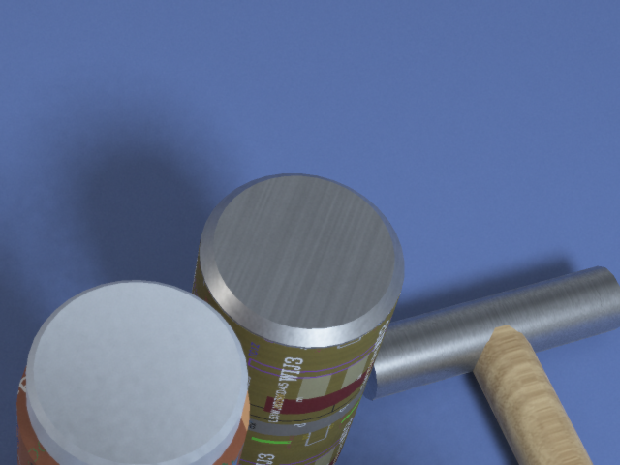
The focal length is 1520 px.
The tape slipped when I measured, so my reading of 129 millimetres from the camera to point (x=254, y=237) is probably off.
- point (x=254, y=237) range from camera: 480 millimetres
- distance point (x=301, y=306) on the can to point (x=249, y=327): 17 millimetres
